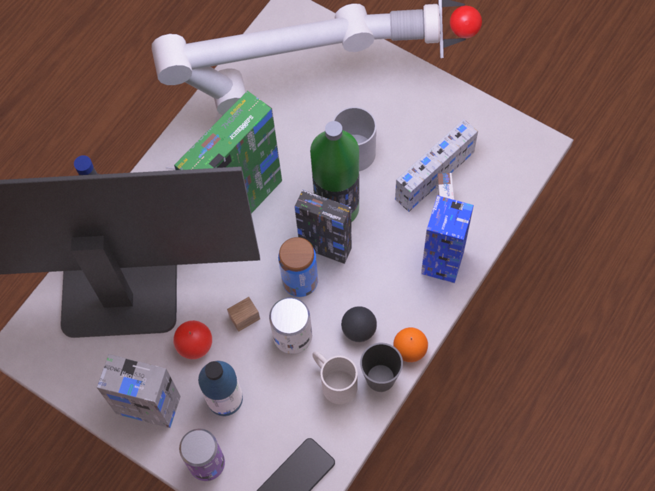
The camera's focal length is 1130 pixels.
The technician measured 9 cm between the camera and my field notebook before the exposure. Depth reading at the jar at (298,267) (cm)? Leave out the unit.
203
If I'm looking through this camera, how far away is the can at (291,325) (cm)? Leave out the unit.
202
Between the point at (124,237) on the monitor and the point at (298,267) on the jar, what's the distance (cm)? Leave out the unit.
32
